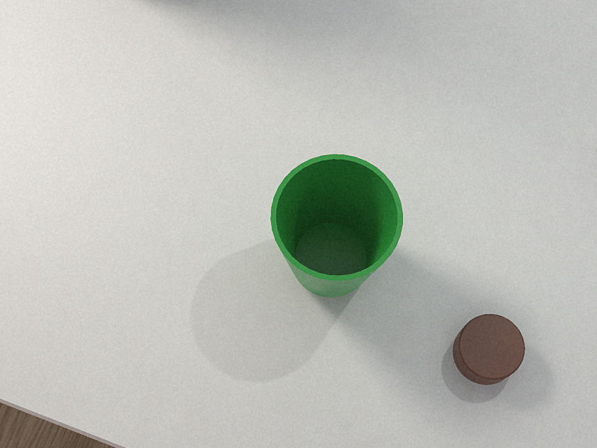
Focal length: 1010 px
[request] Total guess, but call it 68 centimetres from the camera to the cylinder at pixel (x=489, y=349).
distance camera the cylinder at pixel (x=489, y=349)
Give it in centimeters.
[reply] ~60.1 centimetres
